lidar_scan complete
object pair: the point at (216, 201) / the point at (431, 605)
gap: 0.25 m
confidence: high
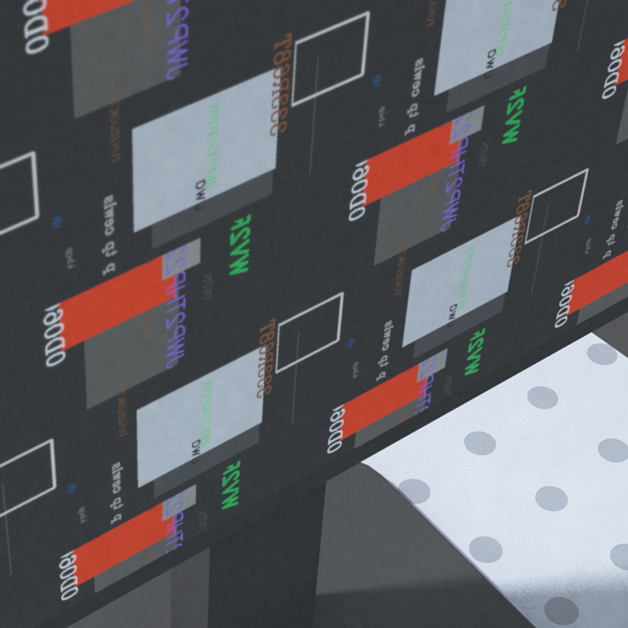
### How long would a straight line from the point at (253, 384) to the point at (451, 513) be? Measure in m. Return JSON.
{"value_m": 0.206}

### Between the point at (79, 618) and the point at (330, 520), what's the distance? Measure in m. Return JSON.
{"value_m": 0.171}

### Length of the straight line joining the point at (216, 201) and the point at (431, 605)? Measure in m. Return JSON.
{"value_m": 0.25}

